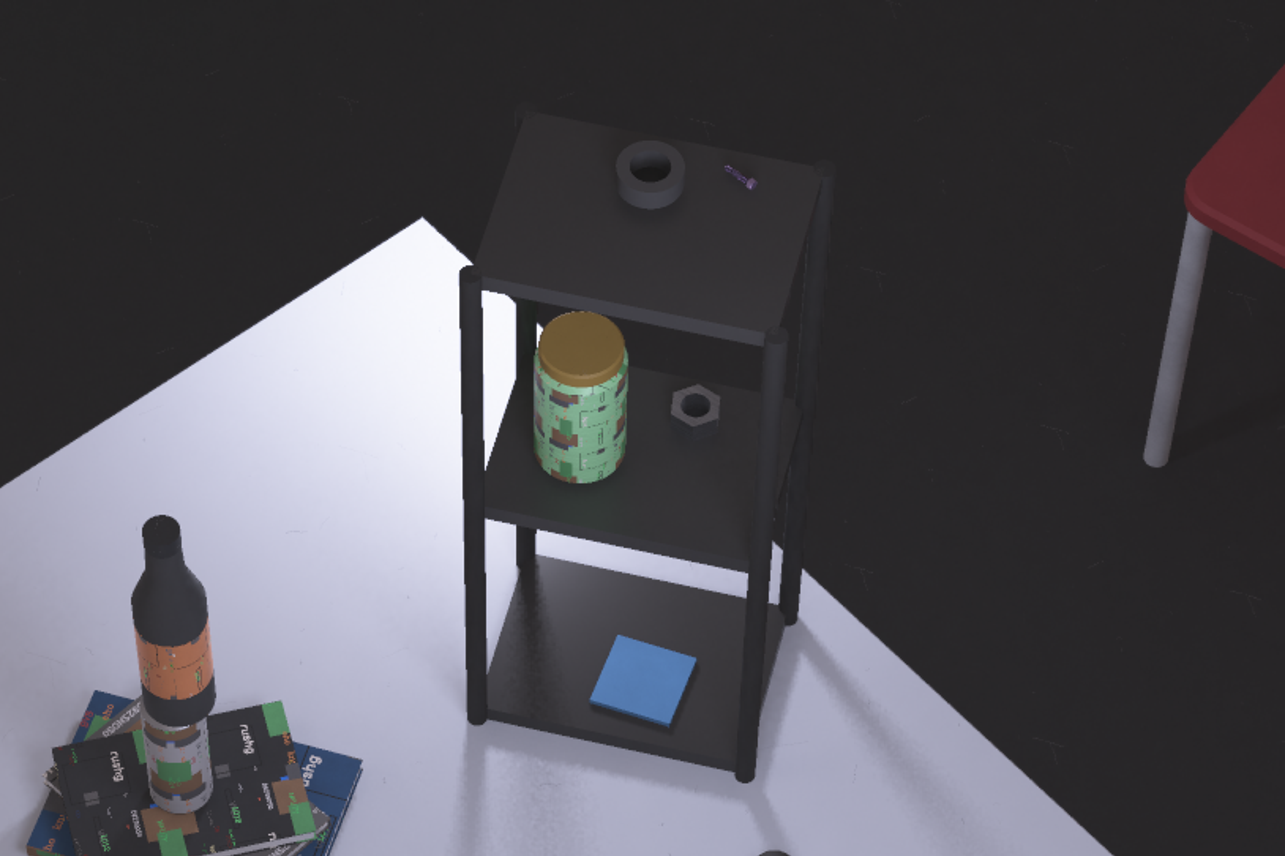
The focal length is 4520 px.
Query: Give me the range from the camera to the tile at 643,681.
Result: 3.9 metres
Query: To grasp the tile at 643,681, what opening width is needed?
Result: 0.07 metres
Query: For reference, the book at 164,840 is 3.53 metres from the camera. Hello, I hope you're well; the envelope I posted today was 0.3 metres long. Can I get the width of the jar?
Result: 0.07 metres
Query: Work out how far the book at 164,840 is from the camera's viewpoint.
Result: 3.53 metres
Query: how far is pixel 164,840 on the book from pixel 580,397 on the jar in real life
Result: 0.51 metres
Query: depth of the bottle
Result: 3.34 metres
